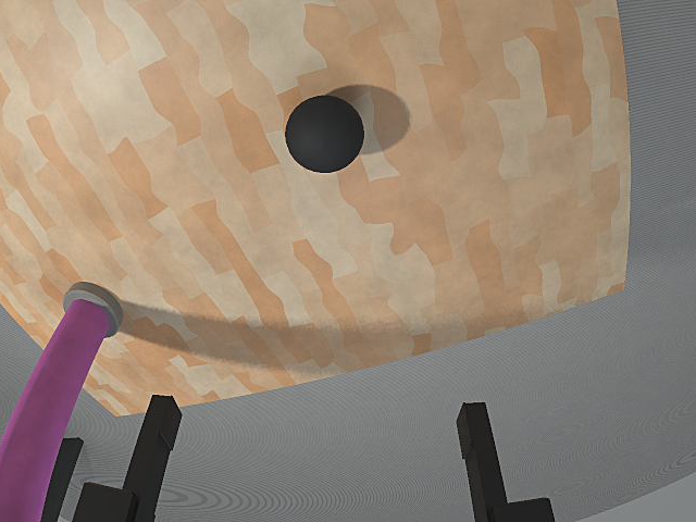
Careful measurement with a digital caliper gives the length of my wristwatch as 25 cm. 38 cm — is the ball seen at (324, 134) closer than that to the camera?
Yes
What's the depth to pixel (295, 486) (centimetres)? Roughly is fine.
224 cm
